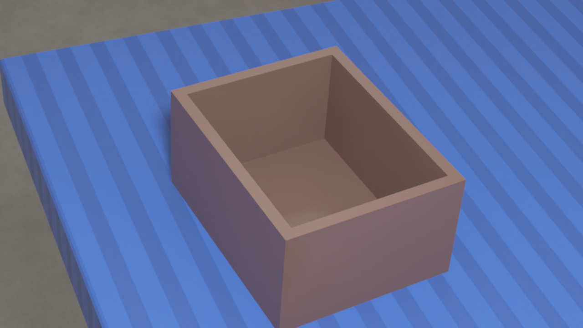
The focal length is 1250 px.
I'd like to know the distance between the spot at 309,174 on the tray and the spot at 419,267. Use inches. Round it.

3

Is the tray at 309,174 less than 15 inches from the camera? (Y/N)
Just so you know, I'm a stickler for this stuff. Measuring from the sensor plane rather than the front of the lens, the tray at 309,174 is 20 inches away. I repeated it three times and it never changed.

N

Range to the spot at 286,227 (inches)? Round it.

17

